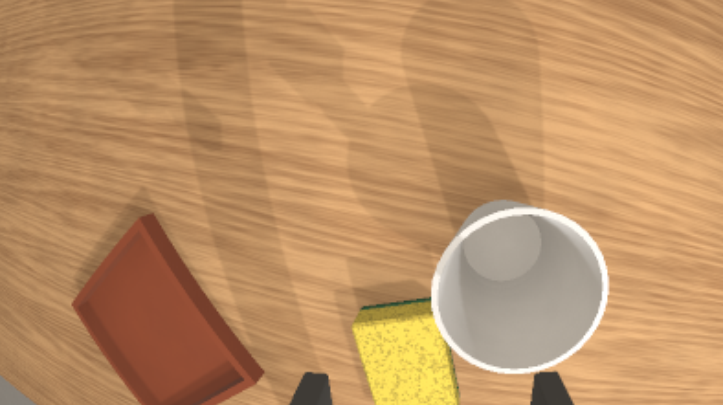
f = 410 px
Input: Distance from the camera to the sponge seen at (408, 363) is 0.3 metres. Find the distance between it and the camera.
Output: 0.3 metres
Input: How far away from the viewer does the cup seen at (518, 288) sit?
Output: 0.285 metres
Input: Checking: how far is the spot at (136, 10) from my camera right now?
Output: 0.346 metres
